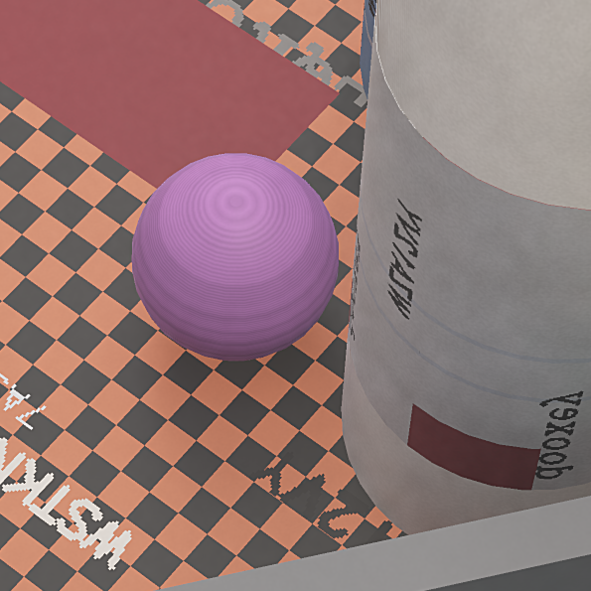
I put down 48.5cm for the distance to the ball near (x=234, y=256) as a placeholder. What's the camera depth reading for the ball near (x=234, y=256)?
57.9cm.
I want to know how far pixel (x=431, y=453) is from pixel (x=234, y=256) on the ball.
6.3cm.
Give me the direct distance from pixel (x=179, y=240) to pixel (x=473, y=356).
9.4cm.
